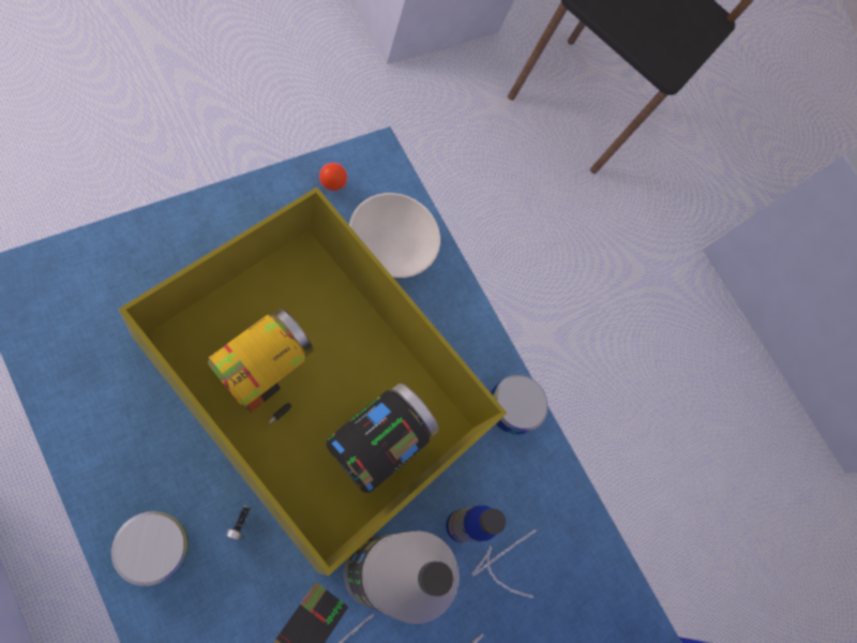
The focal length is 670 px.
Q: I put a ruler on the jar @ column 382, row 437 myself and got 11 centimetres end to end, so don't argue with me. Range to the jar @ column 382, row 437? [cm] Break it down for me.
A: True size ≈ 11.0 cm (as stated)
Opposite edges: (344, 469), (423, 403)
Size in the image = sqrt((423 - 344)^2 + (469 - 403)^2) = 103 px
Depth = focal length * true size / size in the image = 670 * 11.0 / 103 = 71.6 cm
